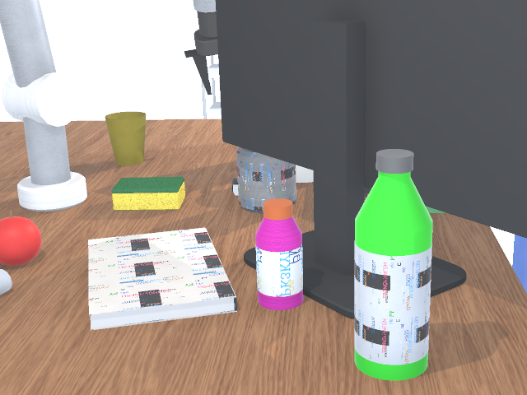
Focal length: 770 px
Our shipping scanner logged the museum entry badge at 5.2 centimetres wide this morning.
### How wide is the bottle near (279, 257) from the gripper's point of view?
4.6 centimetres

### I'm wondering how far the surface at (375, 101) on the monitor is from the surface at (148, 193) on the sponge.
43.3 centimetres

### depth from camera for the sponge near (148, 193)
110.3 centimetres

